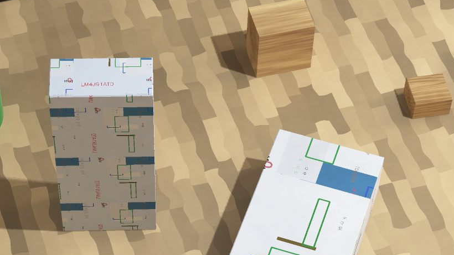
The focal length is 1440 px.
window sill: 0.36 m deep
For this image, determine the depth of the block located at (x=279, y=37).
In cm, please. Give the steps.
True span ≈ 6.6 cm
Endpoints: (246, 43), (314, 31)
Span in pixels = √((314 - 246)² + (43 - 31)²) = 69 px
Distance = focal length × true span / span in pixels = 1440 × 6.6 / 69 = 137.7 cm
